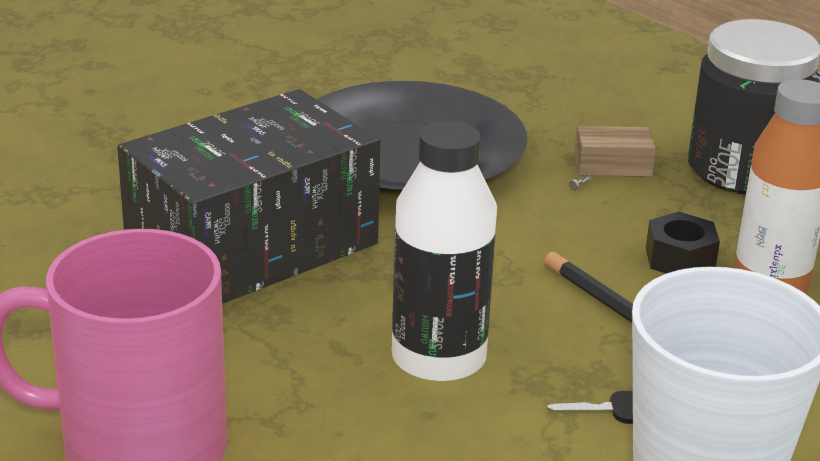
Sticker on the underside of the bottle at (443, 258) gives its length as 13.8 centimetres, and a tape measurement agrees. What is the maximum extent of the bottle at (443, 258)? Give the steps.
Actual size = 13.8 cm, as given
There's nothing to calculate: the length is 13.8 cm.
